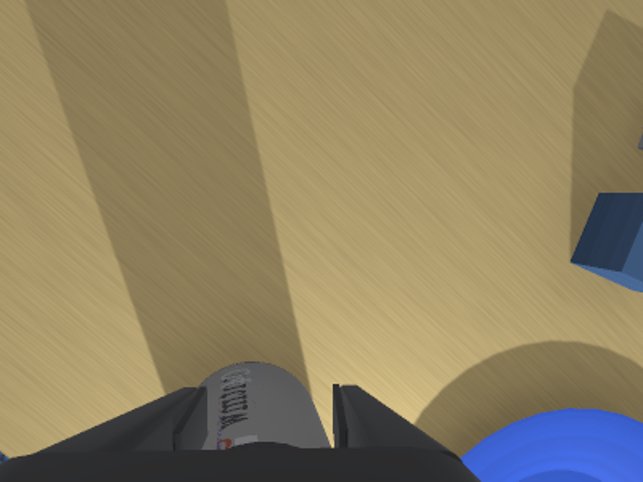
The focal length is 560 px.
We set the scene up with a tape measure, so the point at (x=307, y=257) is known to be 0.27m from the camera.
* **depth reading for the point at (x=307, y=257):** 0.27m.
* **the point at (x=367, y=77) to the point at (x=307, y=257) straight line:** 0.091m.
